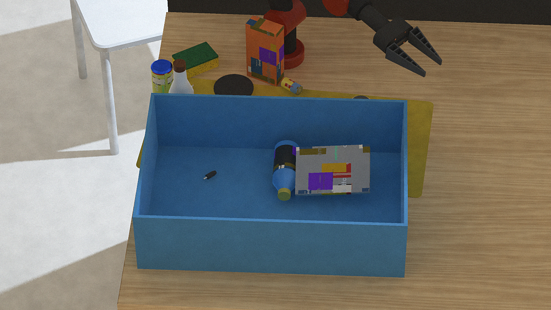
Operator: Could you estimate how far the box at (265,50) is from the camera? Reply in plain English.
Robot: It's 13.8 ft away.
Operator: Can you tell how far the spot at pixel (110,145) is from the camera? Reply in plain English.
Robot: Maybe 17.7 ft.
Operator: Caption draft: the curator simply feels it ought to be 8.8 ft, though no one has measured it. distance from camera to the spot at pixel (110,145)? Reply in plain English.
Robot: 17.7 ft or so.
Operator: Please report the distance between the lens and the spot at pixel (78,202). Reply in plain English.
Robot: I'd say 17.3 ft.
